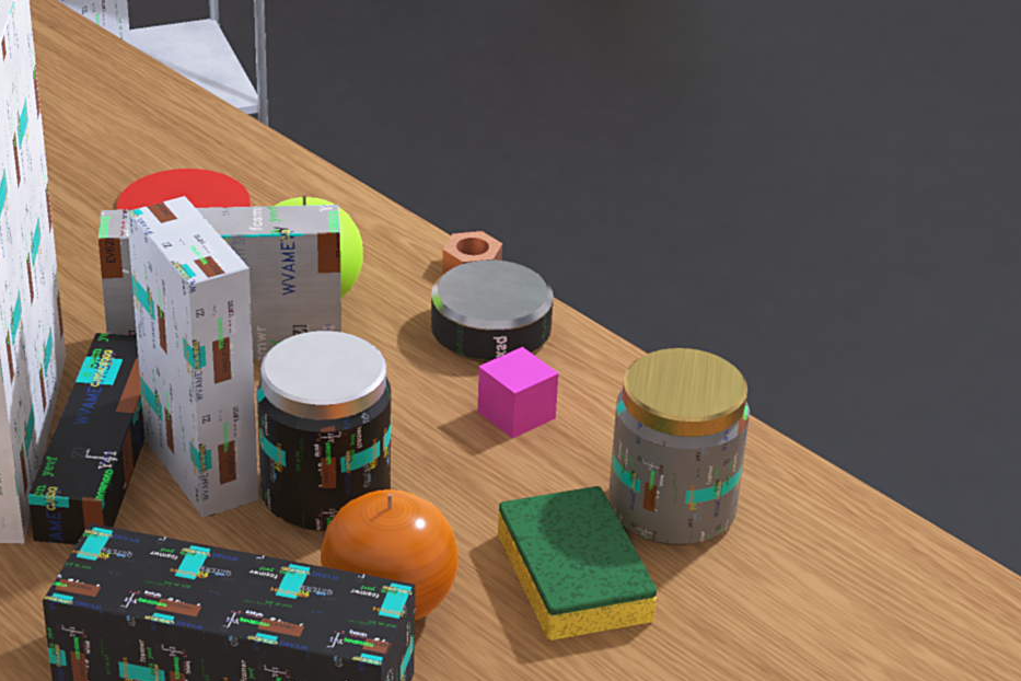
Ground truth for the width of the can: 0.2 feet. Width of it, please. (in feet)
The stated value is 0.2 feet.
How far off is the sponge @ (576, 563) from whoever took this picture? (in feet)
The camera is 3.1 feet from the sponge @ (576, 563).
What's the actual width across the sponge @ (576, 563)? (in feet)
0.2 feet wide.
